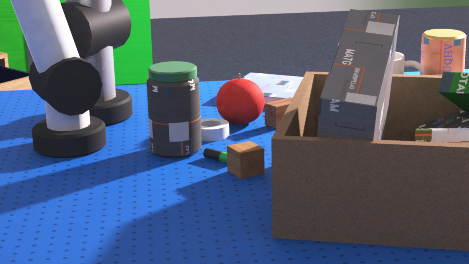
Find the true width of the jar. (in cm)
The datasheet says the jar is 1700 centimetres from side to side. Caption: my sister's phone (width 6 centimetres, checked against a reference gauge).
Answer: I think there's been a mix-up: it looks like 7 centimetres, not 1700 centimetres.
